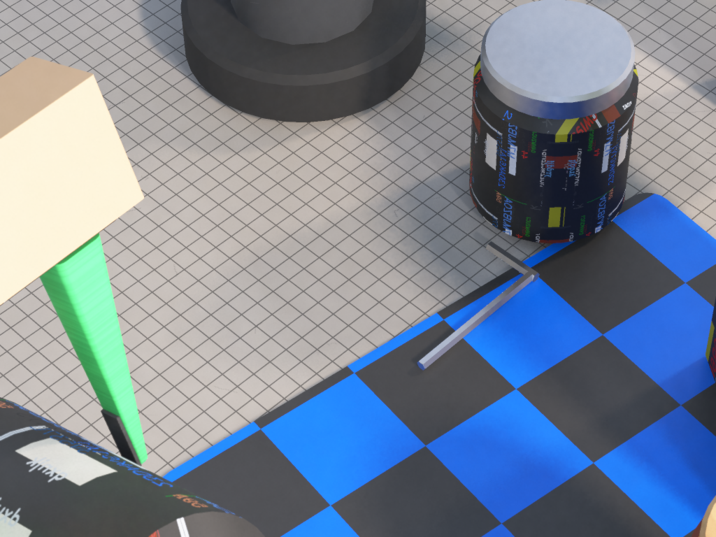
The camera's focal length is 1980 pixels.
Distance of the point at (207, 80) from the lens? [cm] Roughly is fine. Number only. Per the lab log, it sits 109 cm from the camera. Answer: 109
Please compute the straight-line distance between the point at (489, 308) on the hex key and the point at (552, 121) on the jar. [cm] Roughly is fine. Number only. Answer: 10
